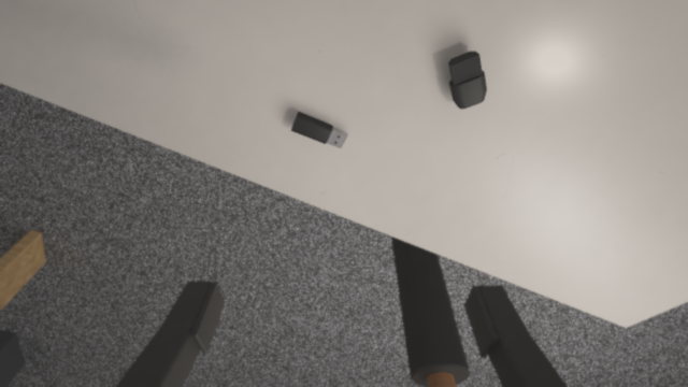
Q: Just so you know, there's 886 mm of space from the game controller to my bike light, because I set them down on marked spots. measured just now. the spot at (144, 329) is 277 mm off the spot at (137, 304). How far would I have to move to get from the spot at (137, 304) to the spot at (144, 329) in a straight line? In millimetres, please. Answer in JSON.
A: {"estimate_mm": 277}
